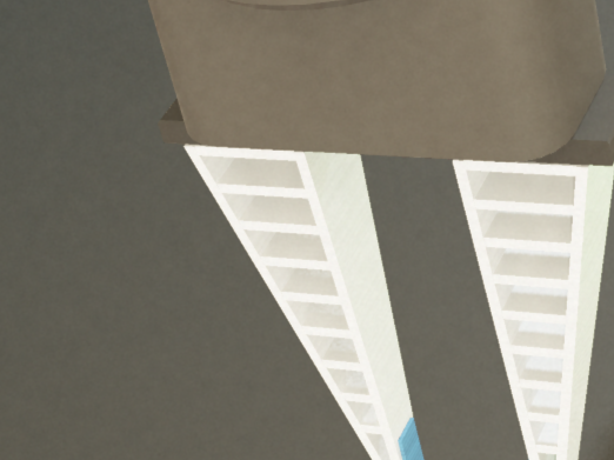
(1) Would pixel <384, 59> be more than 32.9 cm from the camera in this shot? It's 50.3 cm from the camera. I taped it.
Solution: yes
